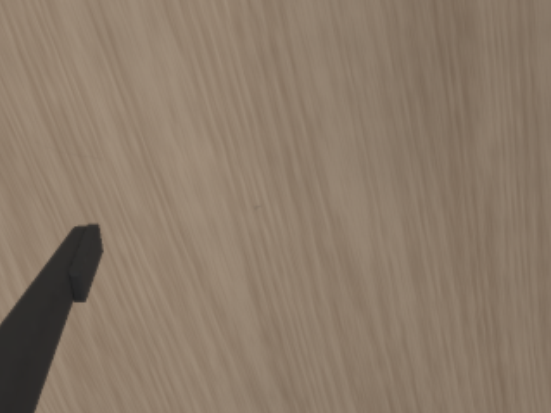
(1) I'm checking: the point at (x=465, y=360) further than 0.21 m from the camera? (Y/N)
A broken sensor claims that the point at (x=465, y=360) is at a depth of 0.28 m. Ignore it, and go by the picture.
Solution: Y
